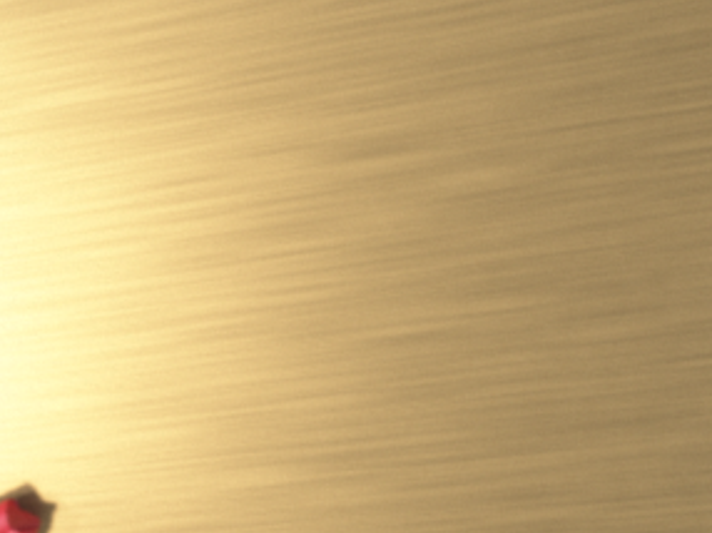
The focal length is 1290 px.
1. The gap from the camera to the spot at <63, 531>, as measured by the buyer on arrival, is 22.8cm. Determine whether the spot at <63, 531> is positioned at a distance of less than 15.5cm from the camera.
No
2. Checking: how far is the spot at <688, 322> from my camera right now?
That's 20.3cm.
